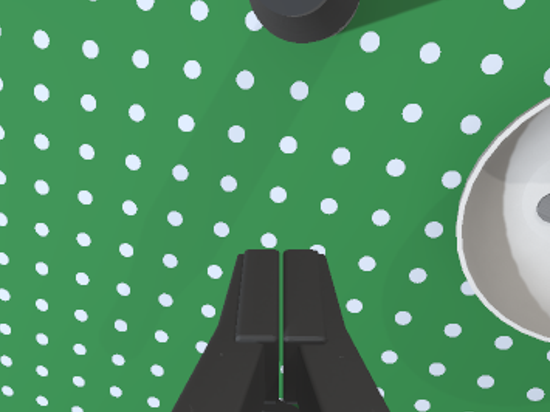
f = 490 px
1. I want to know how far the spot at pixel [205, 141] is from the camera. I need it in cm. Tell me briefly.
Depth: 35.7 cm.
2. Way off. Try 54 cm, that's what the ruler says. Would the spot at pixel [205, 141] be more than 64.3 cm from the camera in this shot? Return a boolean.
False
